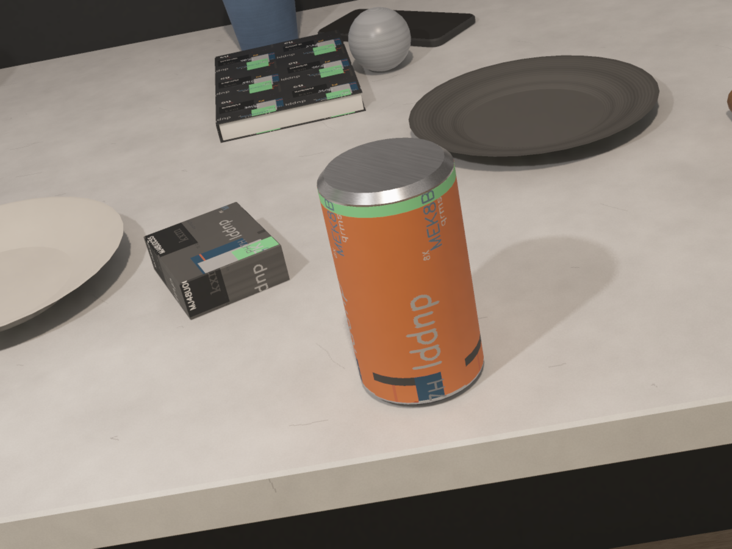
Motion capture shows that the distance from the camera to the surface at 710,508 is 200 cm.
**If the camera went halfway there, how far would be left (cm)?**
100 cm

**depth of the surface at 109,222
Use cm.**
about 93.2 cm

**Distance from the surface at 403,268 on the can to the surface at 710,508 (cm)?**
about 159.2 cm

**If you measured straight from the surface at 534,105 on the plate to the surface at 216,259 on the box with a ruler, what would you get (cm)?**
about 38.9 cm

